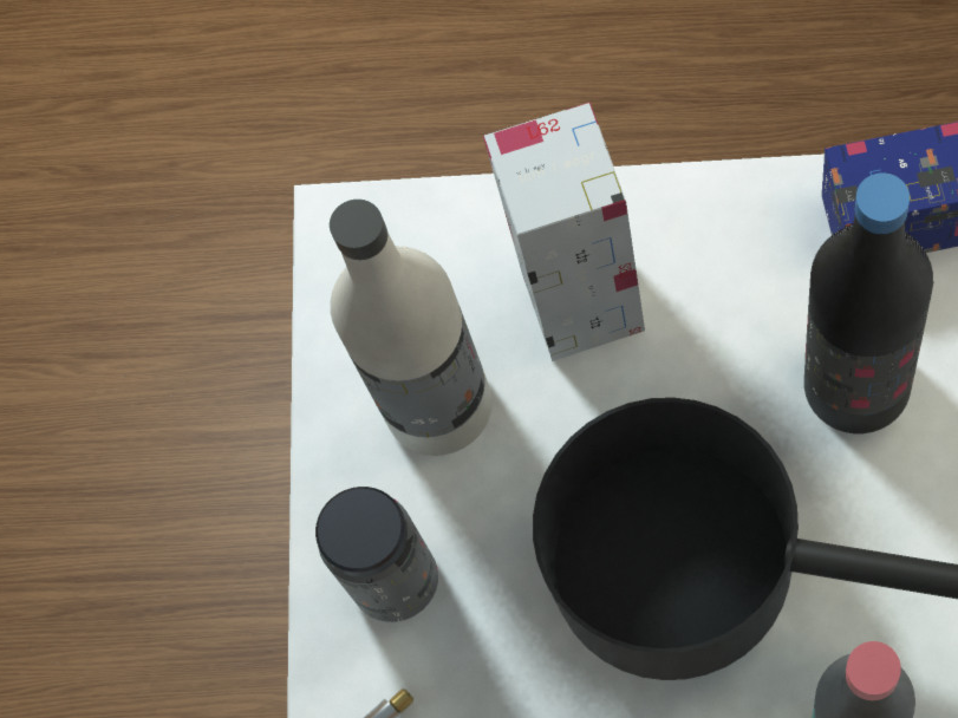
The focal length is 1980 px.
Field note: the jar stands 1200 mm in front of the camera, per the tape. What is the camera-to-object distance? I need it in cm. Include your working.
Depth = 120.0 cm (your figure)
No estimate is needed, so the answer is 120.0 cm.
